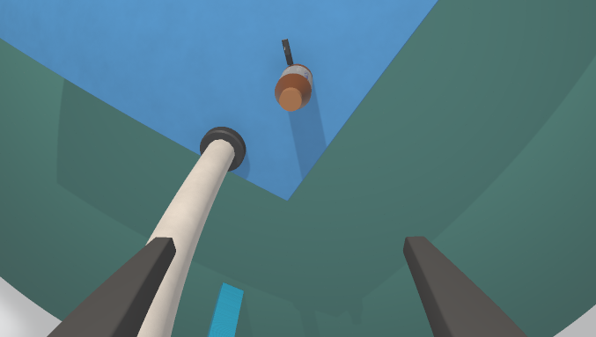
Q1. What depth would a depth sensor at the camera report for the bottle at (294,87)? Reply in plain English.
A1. 15.6 inches.

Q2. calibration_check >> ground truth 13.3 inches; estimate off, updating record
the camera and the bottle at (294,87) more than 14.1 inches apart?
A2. No

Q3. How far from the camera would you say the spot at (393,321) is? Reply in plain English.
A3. It's 68.2 inches away.

